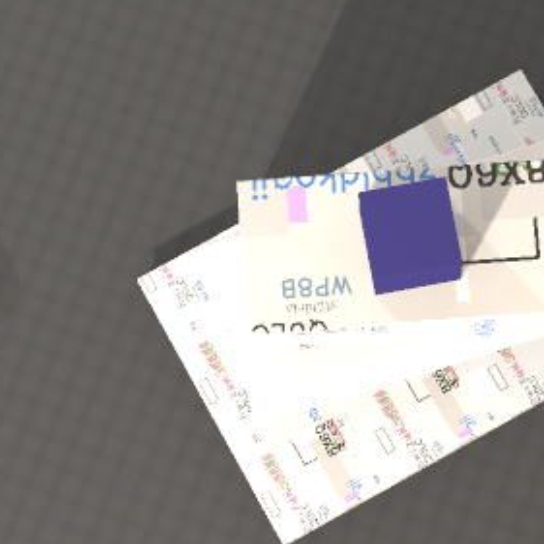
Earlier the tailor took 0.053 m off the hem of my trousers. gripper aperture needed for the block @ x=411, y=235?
I'd put it at 0.04 m.
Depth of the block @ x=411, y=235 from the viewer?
Roughly 1.47 m from the viewpoint.
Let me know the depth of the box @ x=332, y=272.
Roughly 1.51 m from the viewpoint.
